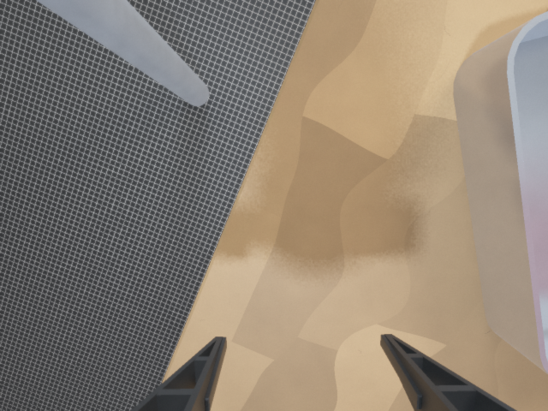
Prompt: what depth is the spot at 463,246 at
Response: 16.6 centimeters

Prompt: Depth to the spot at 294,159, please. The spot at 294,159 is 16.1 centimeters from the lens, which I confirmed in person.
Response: 16.1 centimeters

